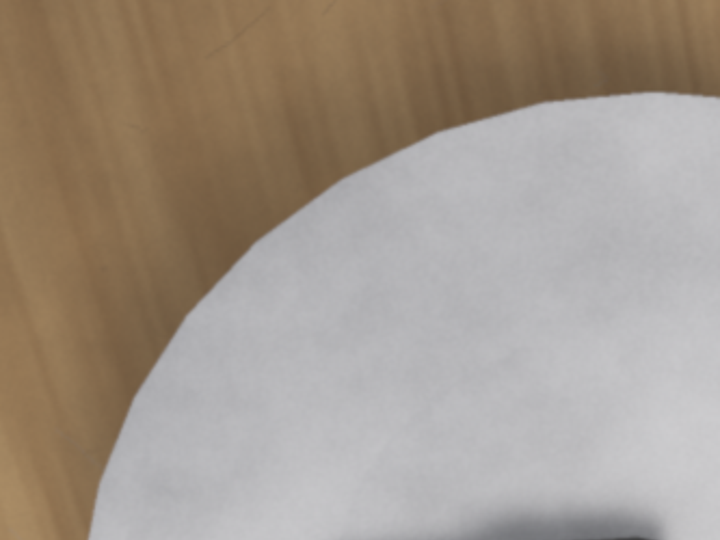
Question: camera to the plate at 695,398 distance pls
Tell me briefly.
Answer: About 16cm from the camera.

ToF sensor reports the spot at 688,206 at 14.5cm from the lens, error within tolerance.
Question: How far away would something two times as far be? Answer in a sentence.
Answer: Going by the figure you gave, it's 29cm.

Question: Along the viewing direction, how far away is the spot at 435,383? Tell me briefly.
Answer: 16.4cm from the camera.

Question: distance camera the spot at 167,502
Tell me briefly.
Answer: Depth: 15.5cm.

